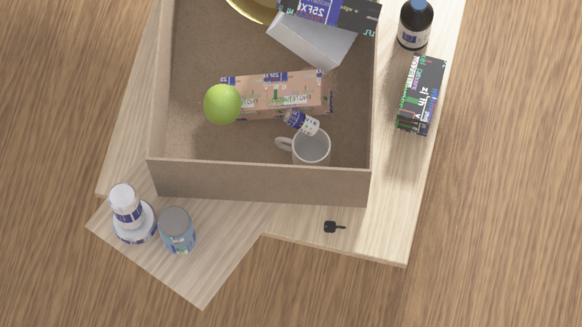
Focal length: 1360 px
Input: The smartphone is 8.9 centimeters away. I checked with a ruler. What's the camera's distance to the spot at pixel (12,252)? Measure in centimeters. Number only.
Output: 344
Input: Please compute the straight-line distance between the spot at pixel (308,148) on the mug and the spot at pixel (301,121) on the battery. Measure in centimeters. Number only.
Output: 12
